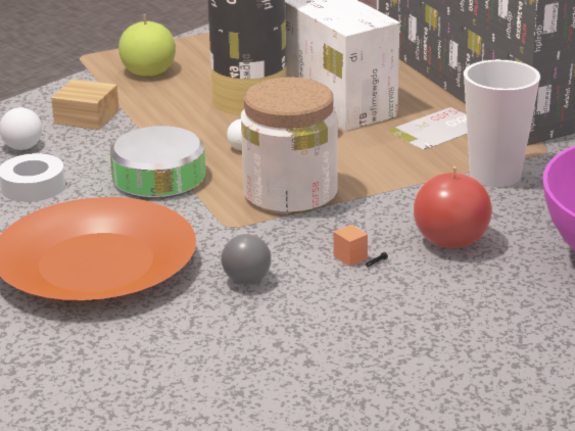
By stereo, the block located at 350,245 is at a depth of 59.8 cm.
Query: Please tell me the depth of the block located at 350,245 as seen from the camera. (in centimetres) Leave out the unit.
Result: 59.8
